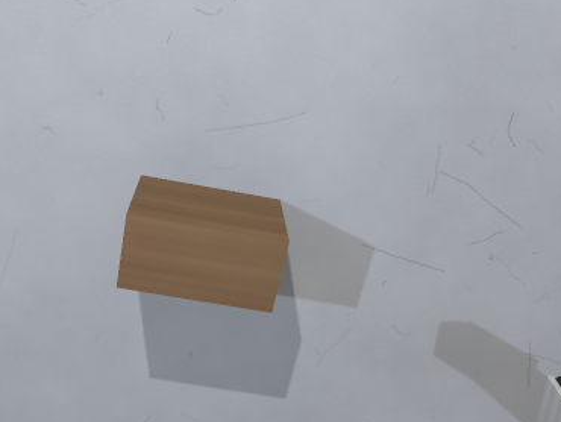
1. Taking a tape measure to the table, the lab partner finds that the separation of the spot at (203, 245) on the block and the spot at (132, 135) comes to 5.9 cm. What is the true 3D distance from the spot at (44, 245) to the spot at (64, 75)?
Approx. 7.3 cm
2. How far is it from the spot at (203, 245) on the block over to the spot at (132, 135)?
5.9 cm
